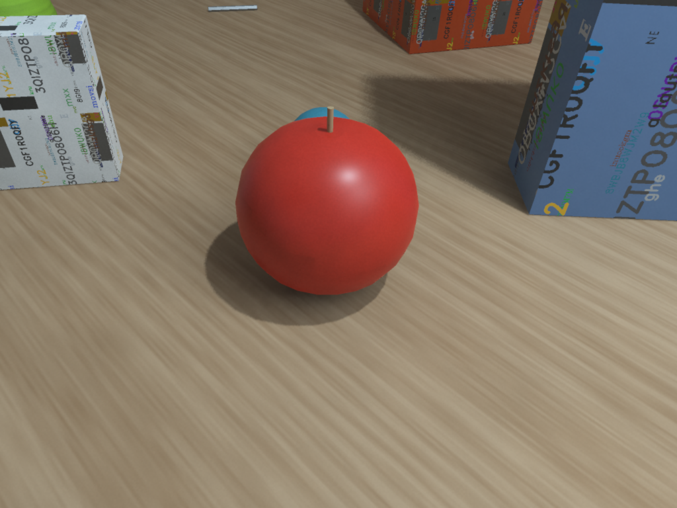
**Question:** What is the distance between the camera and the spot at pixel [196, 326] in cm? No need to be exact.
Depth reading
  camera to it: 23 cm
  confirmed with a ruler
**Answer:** 23

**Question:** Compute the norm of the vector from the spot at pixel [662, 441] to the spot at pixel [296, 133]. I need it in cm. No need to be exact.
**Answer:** 18

